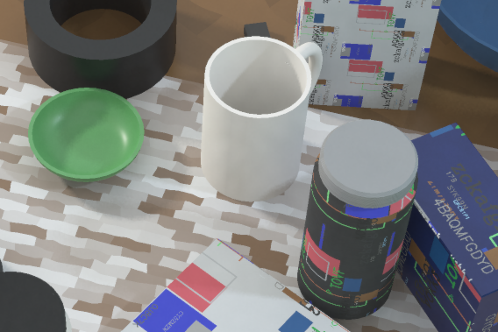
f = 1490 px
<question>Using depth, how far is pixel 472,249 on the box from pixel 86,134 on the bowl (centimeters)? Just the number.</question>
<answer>30.8</answer>
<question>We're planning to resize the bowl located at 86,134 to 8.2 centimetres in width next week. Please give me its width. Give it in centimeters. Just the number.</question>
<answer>8.3</answer>
